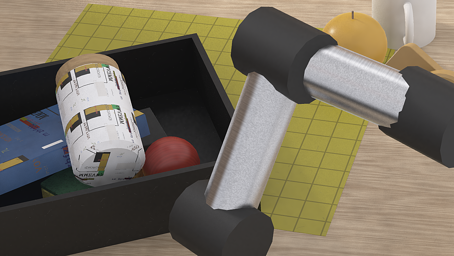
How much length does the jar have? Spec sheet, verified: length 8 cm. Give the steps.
Real size ≈ 8.0 cm (your figure)
So the length is 8.0 cm.
